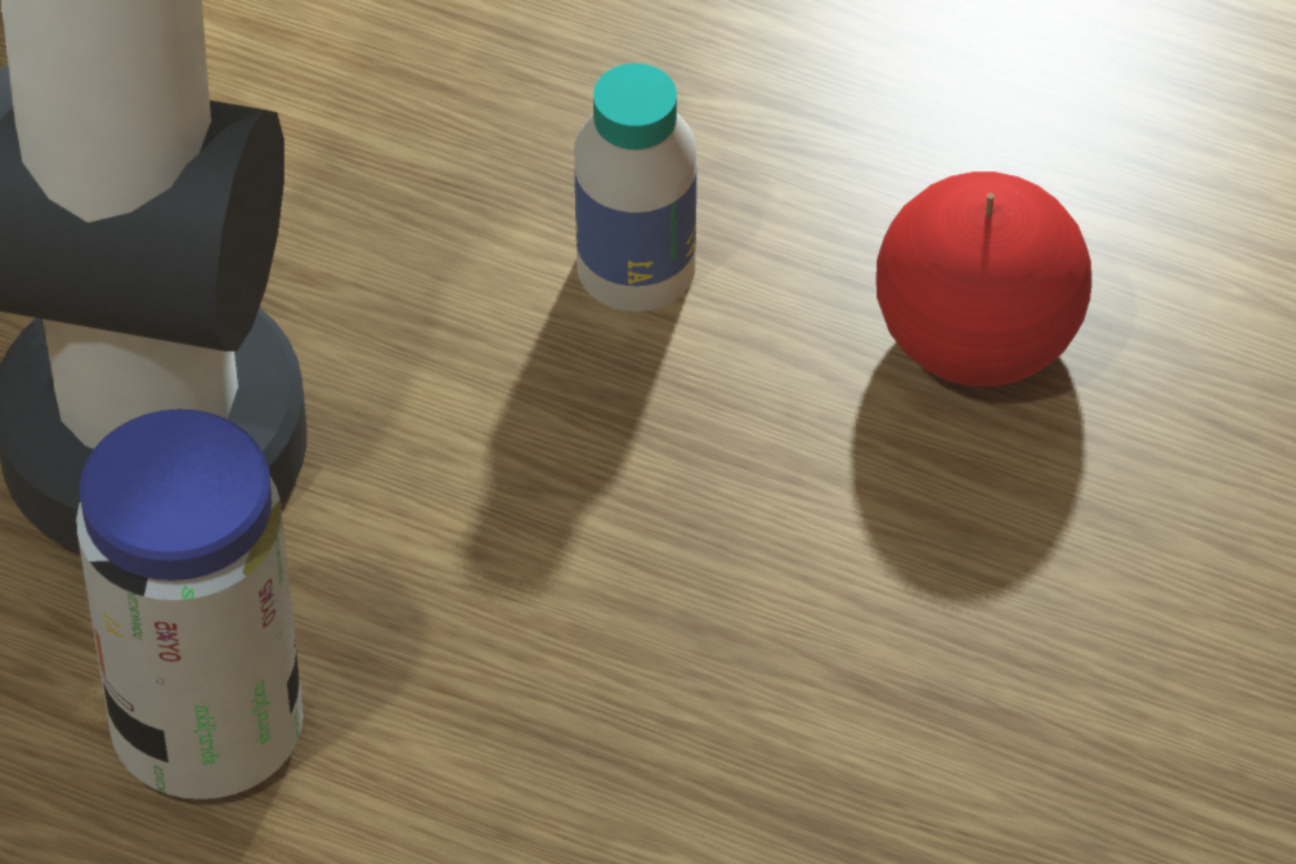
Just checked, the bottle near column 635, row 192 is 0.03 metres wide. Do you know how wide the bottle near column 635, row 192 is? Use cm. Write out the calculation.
True size = 3.0 cm (your figure)
There's nothing to calculate: the width is 3.0 cm.
